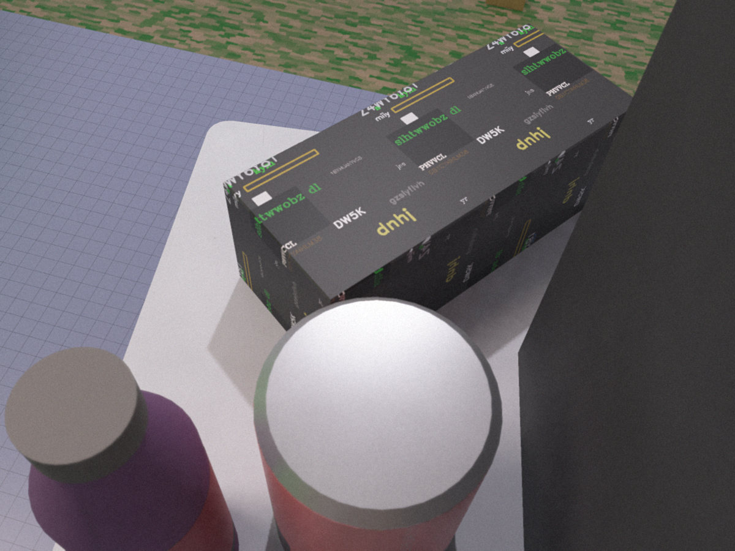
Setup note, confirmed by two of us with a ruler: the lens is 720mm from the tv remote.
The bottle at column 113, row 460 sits 170mm from the camera.
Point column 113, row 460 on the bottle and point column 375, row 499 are 68mm apart.
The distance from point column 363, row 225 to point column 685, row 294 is 152mm.
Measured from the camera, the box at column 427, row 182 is 310mm away.
